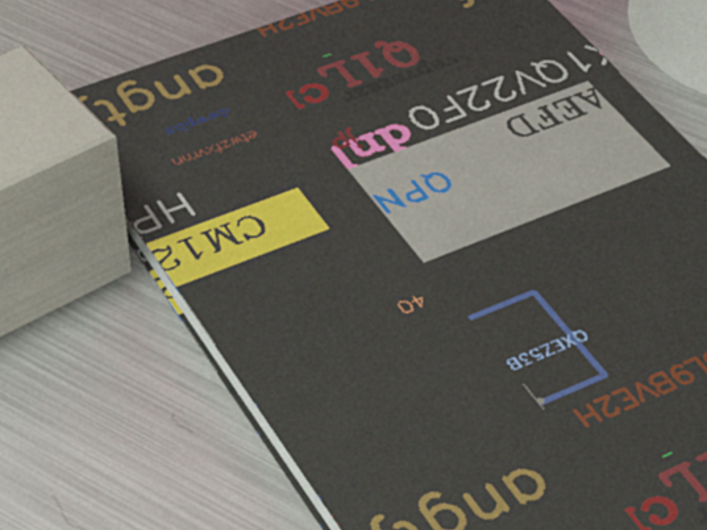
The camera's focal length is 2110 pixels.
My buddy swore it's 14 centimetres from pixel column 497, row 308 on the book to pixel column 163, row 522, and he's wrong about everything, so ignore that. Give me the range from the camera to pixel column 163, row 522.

I'd say 50.9 centimetres.

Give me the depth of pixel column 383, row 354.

Approximately 53.2 centimetres.

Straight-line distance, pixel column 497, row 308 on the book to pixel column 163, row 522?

Somewhere around 10.3 centimetres.

